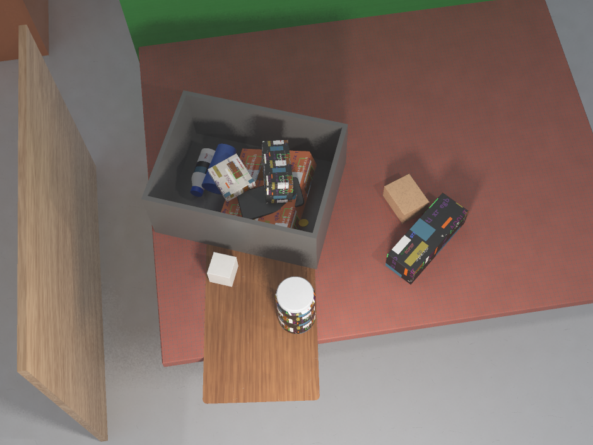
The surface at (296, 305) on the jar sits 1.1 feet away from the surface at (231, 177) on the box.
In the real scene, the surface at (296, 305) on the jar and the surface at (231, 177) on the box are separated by 1.1 feet, point to point.
